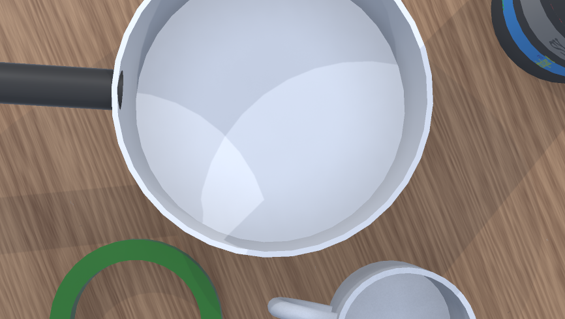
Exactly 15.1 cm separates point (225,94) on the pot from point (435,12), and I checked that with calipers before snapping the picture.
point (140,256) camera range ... 94 cm.
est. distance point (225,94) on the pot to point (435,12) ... 15.1 cm.
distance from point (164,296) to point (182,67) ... 15.2 cm.
